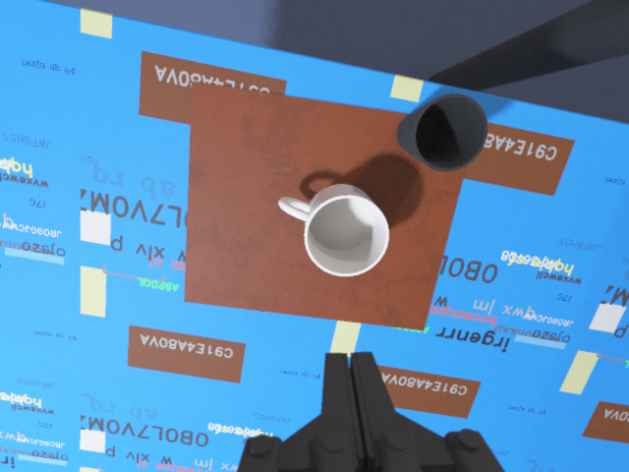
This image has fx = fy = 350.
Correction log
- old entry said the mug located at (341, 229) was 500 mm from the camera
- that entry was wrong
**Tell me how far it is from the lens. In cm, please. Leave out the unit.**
45.8

